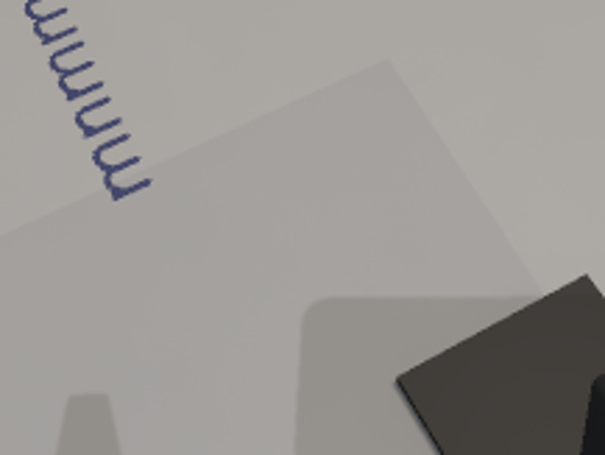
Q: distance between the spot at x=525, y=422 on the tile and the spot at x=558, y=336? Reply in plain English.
I get 2.2 cm.
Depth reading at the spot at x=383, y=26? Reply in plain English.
That's 26.6 cm.
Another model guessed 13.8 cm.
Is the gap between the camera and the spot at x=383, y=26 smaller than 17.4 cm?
no
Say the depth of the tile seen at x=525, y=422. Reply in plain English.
About 22 cm from the camera.
